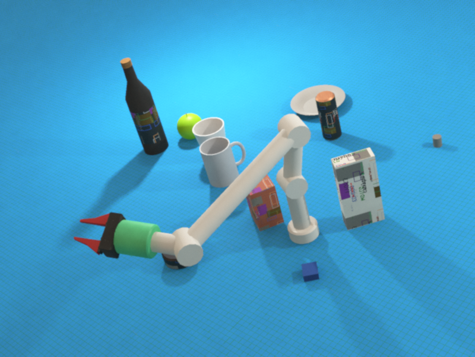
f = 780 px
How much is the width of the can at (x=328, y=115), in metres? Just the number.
0.05
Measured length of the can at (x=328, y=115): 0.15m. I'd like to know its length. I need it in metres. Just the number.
0.15
